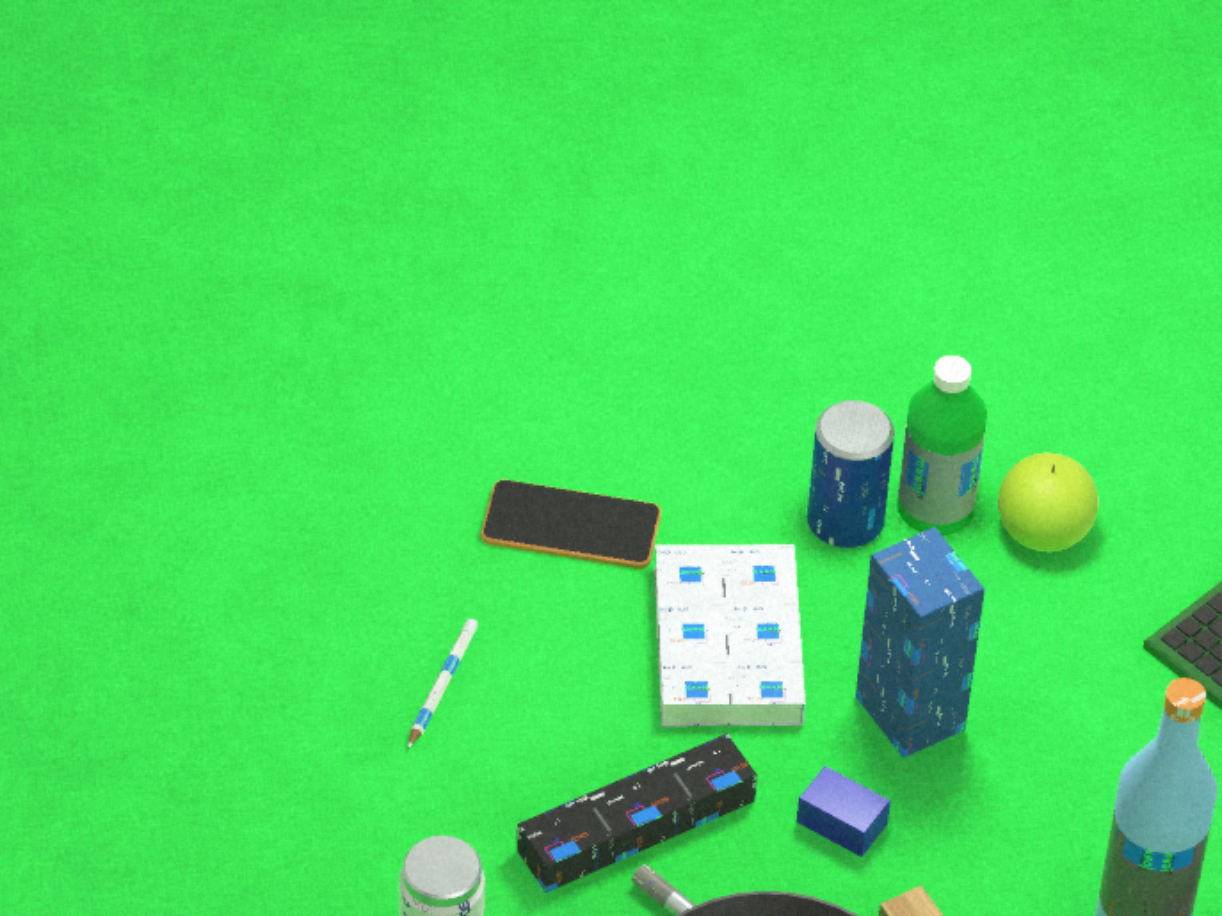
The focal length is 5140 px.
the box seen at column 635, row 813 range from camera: 14 ft
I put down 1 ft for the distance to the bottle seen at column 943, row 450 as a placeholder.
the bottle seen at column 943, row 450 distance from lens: 14 ft
